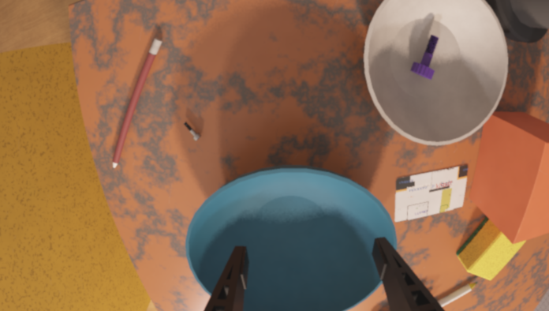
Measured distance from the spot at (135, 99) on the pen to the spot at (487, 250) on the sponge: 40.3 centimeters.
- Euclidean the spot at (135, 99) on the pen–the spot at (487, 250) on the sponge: 40.3 centimeters
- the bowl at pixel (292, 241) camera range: 28.2 centimeters
